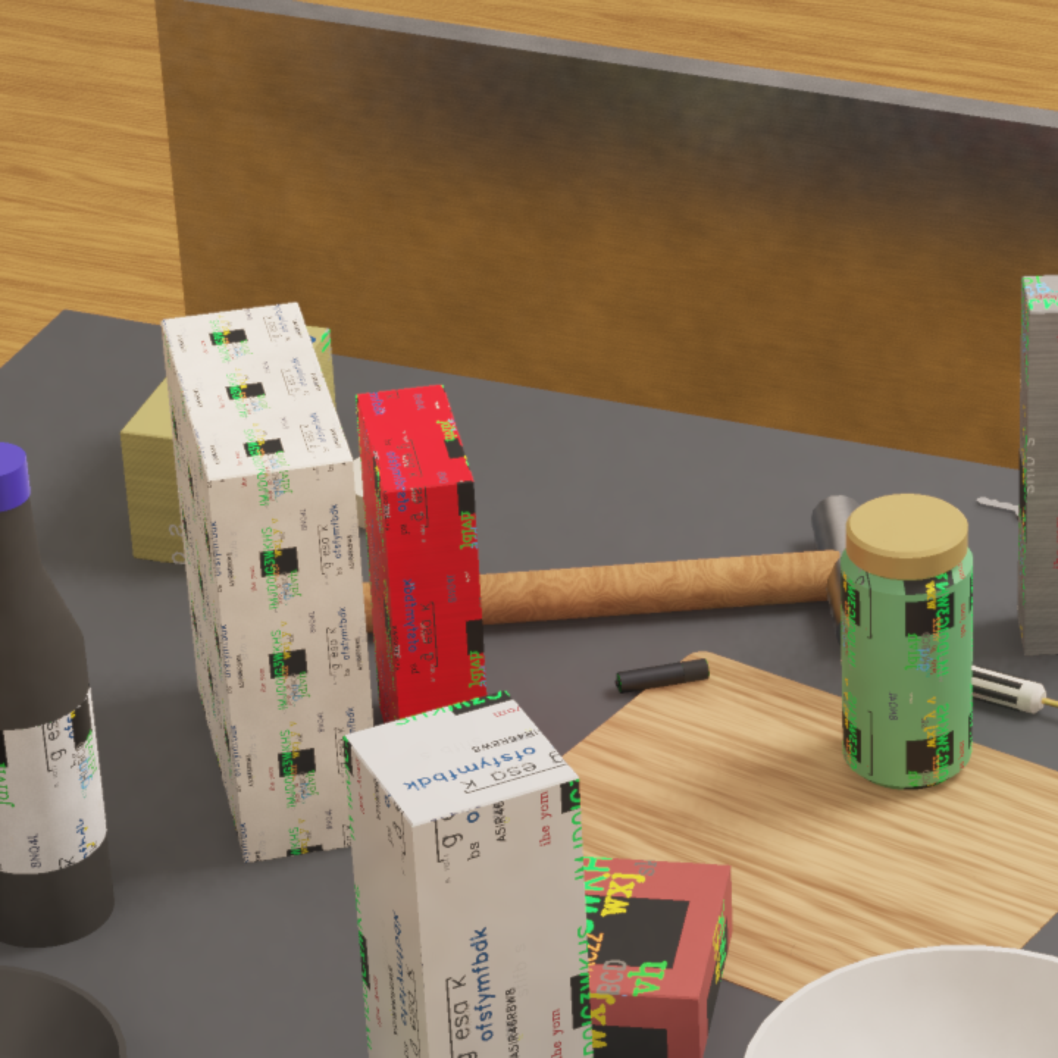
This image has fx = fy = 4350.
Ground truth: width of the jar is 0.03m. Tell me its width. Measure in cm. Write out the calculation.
Actual size ≈ 3.0 cm (as stated)
So the width is 3.0 cm.
